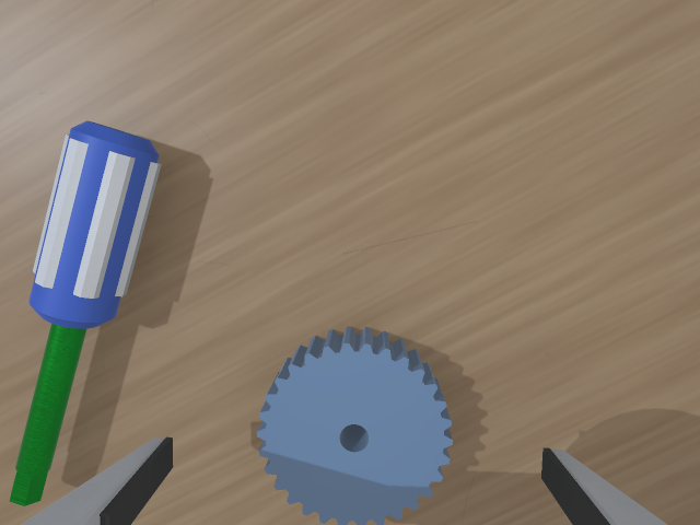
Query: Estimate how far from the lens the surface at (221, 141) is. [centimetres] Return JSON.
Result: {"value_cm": 14.3}
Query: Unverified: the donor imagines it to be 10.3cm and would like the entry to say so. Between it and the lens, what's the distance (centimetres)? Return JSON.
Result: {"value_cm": 14.3}
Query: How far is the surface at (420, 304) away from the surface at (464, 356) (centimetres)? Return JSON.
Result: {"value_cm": 2}
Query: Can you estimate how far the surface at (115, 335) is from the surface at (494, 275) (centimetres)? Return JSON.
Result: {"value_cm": 11.2}
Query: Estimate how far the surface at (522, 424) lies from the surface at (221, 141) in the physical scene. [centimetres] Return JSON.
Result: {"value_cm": 11.9}
